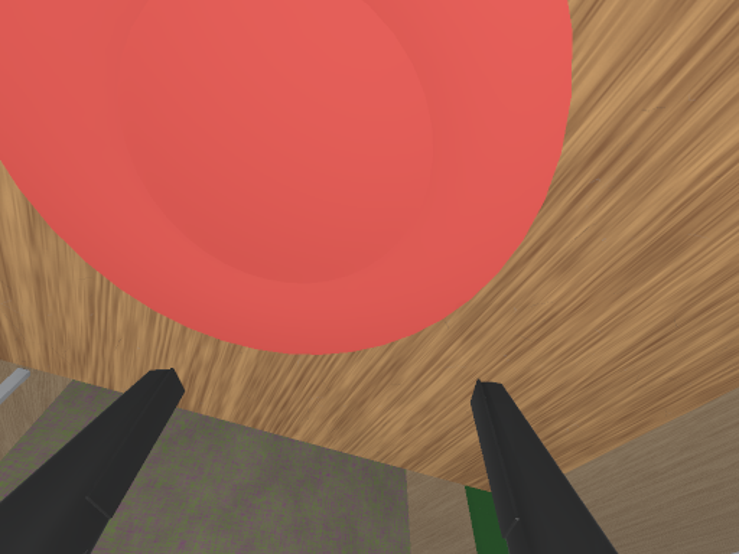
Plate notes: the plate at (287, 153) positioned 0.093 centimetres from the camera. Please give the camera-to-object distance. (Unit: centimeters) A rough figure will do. I think there's been a mix-up: it looks like 16 centimetres, not 0.093 centimetres.
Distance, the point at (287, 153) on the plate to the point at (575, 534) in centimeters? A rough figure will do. Somewhere around 16 centimetres.
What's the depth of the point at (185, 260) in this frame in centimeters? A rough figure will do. 19 centimetres or so.
